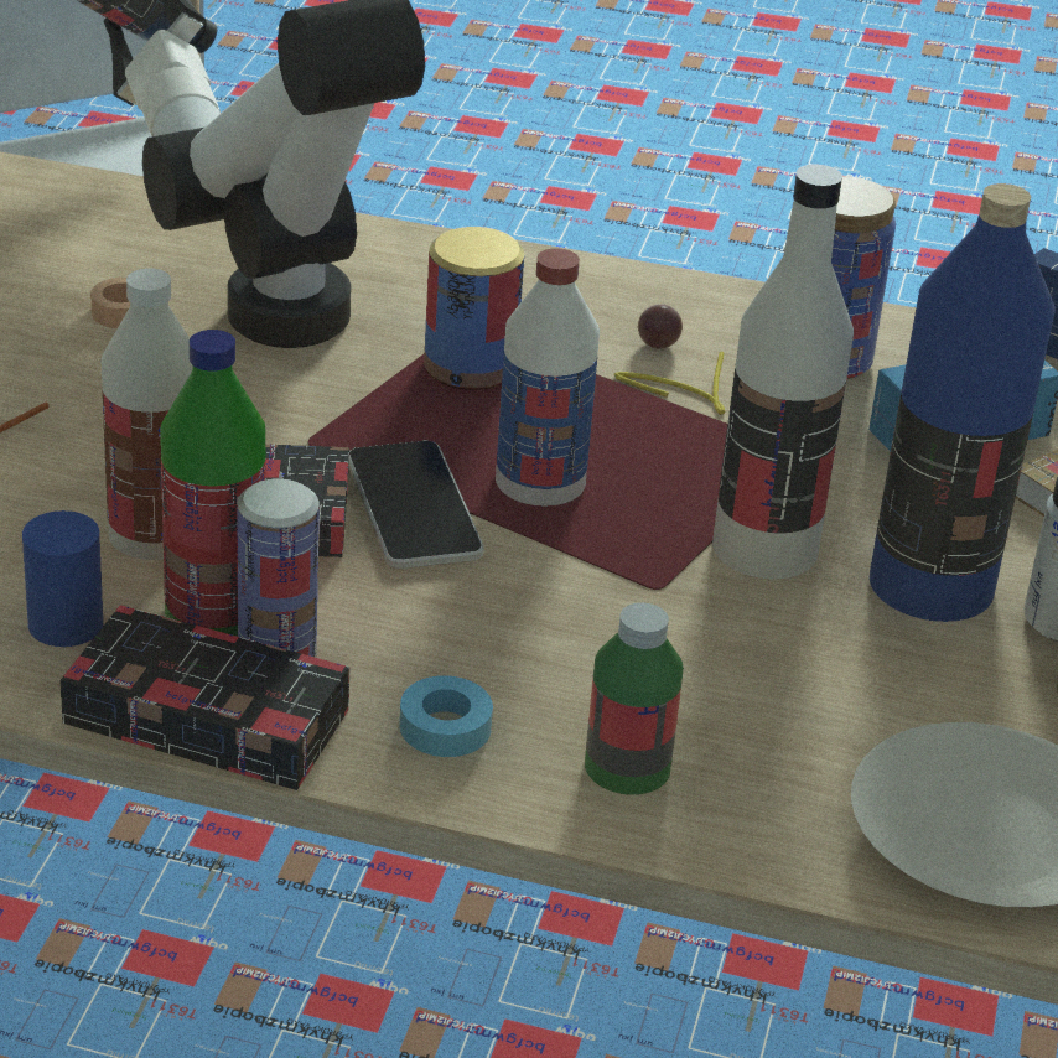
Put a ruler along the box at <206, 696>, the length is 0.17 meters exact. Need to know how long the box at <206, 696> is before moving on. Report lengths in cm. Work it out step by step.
Actual span ≈ 17.0 cm (given)
Answer: 17.0 cm
